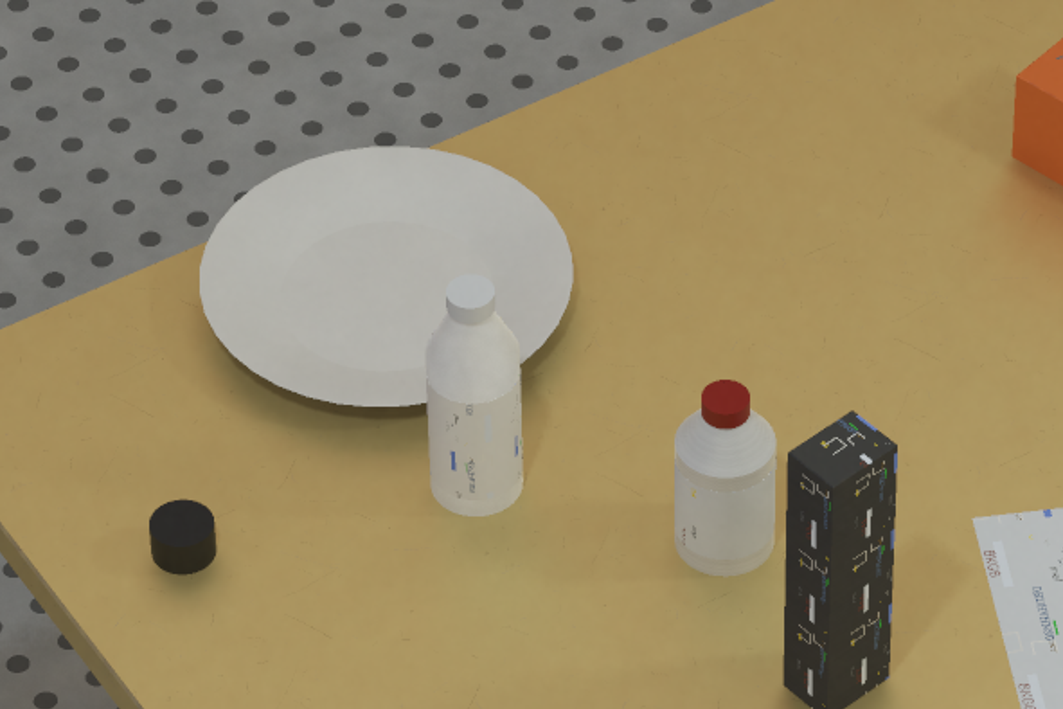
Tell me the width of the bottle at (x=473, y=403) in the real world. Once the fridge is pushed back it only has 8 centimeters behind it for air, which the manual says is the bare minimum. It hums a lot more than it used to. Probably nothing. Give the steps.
Distance ≈ 376.4 cm
Endpoints: (426, 396), (520, 393)
Size in pixels = √((520 - 426)² + (396 - 393)²) = 94 px
Focal length ≈ 6090 px
Real size = distance × size in pixels / focal length = 376.4 × 94 / 6090 = 5.8 cm
